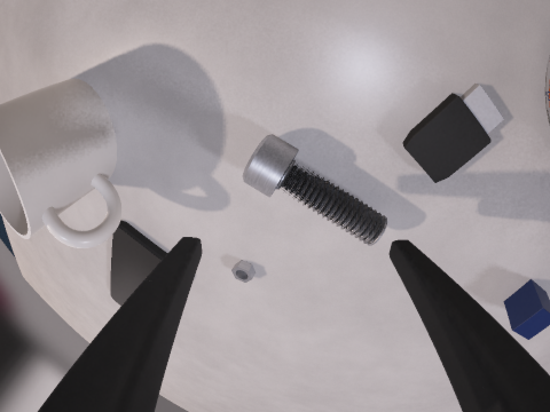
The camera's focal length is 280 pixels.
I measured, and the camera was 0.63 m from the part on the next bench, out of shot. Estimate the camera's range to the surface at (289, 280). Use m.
0.177 m

